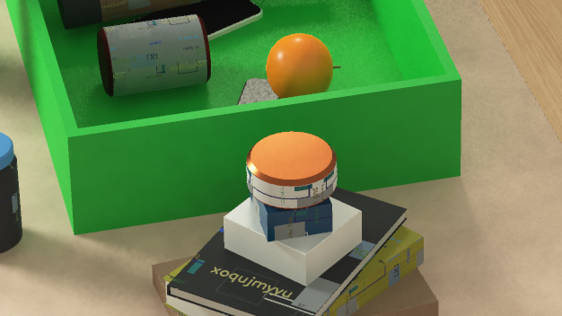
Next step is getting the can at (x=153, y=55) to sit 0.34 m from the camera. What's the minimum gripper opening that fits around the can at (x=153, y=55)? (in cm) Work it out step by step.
Distance ~ 347.5 cm
Edges: (149, 20), (158, 89)
Apparent size = sqrt((158 - 149)**2 + (89 - 20)**2) = 70 px
Focal length ~ 3310 px
Real size = distance * apparent size / focal length = 347.5 * 70 / 3310 = 7.3 cm
